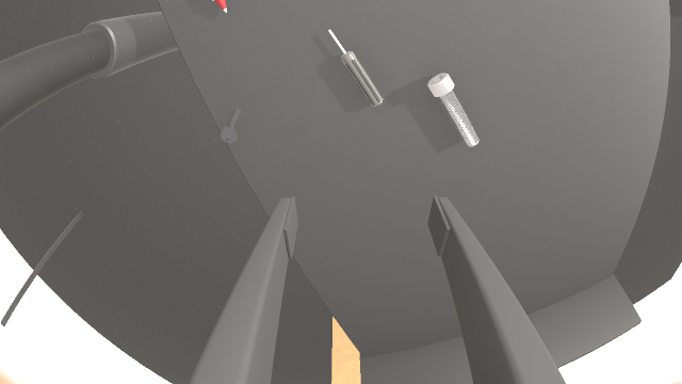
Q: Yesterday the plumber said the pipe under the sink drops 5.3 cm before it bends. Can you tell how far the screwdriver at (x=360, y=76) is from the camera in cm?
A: about 33.6 cm
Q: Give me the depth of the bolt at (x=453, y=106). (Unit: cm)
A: about 35 cm
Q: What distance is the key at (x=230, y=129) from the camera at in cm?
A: about 38.8 cm
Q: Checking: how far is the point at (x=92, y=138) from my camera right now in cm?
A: about 130.7 cm
